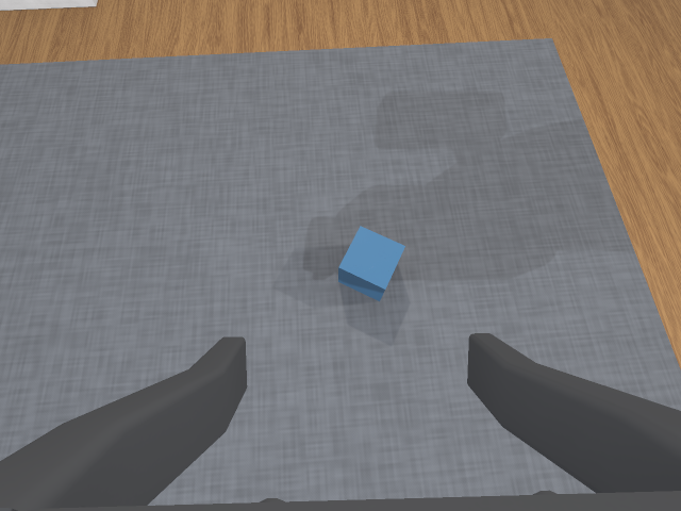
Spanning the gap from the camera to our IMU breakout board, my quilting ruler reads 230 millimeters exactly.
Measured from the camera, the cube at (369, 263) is 225 millimeters away.
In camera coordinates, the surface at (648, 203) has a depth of 1134 millimeters.
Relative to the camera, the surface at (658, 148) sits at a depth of 1209 millimeters.
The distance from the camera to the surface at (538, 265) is 260 millimeters.
